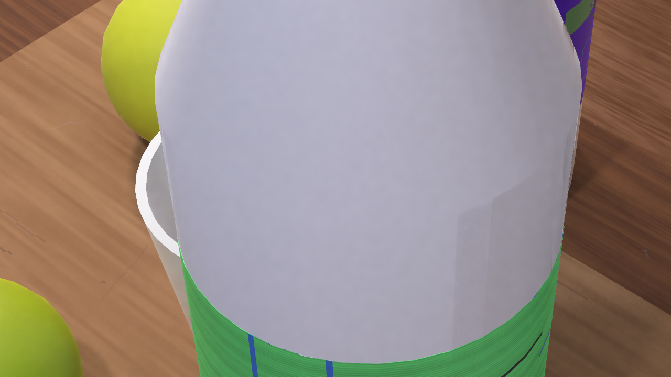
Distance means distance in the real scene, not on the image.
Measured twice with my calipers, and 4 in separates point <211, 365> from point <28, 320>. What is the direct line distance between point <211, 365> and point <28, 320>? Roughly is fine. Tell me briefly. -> The distance from point <211, 365> to point <28, 320> is 4 in.
